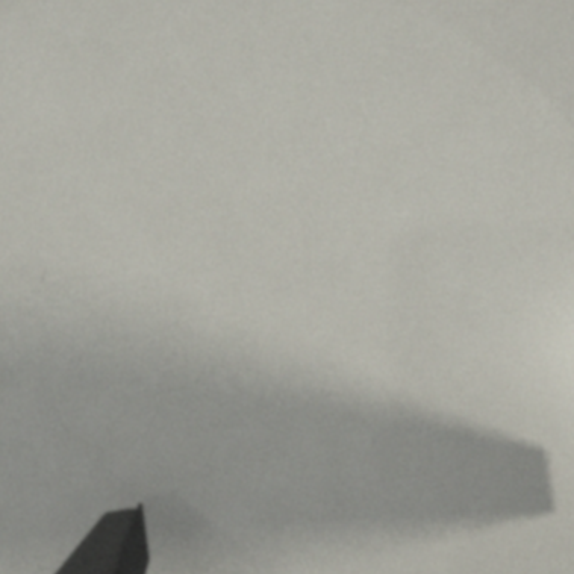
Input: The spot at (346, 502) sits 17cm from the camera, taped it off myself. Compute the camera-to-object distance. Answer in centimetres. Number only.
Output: 17
